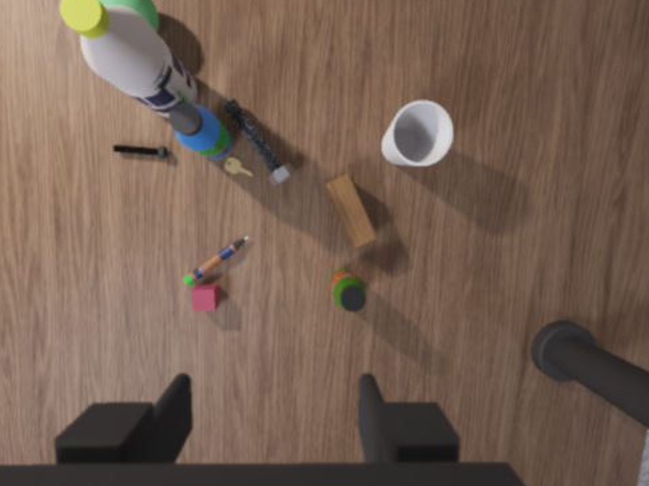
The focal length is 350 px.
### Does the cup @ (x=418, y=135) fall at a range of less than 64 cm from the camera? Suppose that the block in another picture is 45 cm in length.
Yep

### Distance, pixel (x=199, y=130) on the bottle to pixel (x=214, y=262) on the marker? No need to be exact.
19 cm

